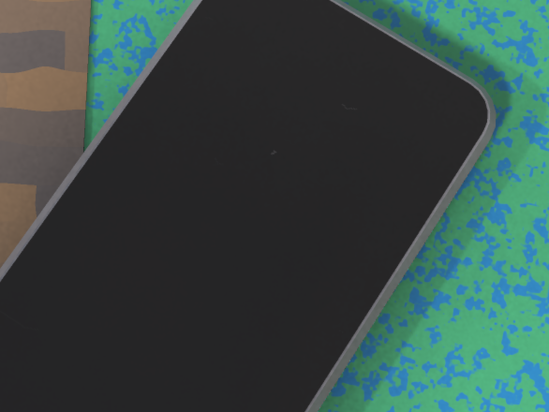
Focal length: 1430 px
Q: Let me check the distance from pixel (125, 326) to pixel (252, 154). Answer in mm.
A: about 44mm
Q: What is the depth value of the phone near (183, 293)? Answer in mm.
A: about 283mm
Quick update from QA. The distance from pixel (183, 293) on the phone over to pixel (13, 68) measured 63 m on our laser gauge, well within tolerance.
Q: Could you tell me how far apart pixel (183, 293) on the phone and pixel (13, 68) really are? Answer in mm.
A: It looks closer to 63mm, so I'd double-check that 63 m.
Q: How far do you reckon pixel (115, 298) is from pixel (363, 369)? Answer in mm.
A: about 52mm
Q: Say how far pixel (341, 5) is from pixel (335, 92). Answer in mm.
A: about 20mm
